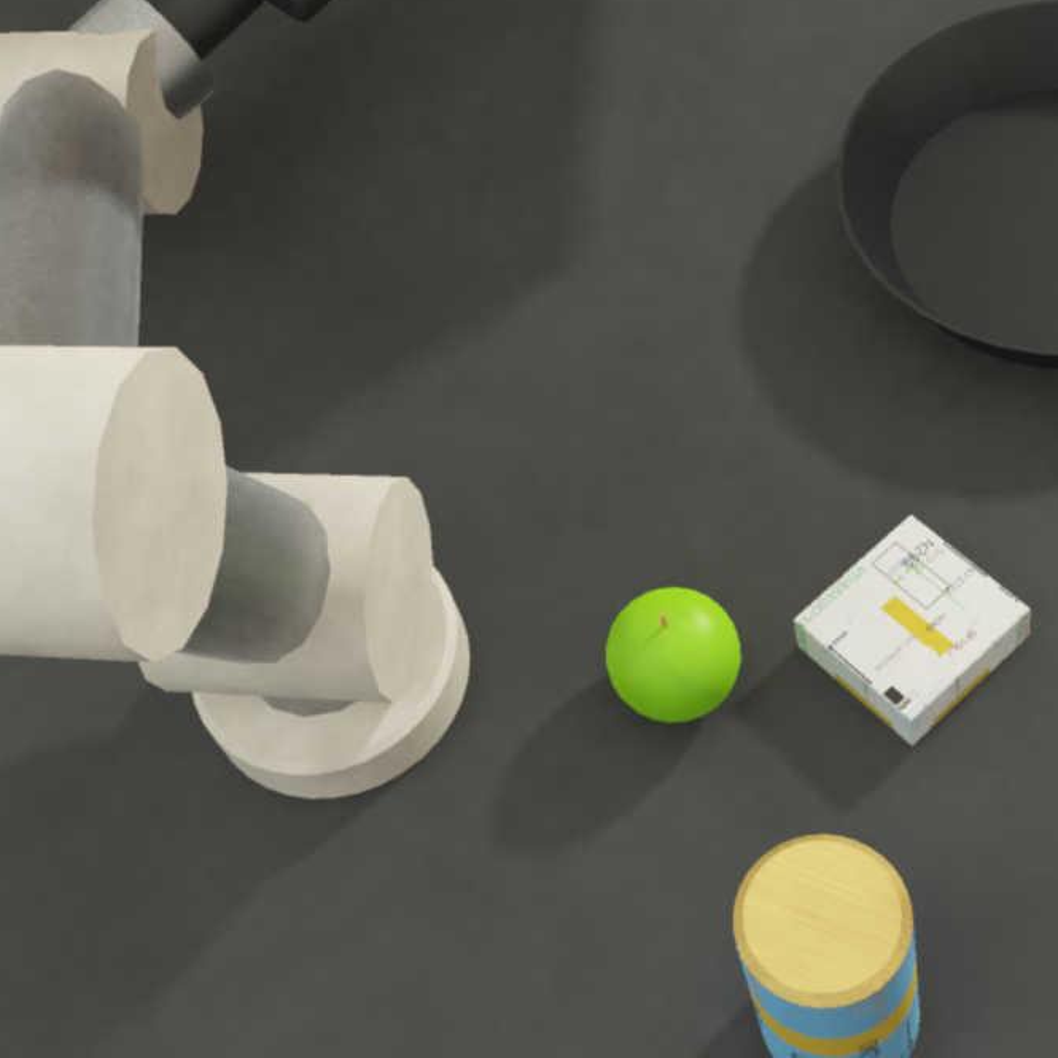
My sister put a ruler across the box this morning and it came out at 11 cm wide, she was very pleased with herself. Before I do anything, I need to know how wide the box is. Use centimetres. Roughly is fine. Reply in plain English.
You said it's 11 cm.
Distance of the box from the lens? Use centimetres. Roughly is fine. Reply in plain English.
It's 117 cm away.
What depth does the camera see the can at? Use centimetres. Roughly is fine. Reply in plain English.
That's 94 cm.
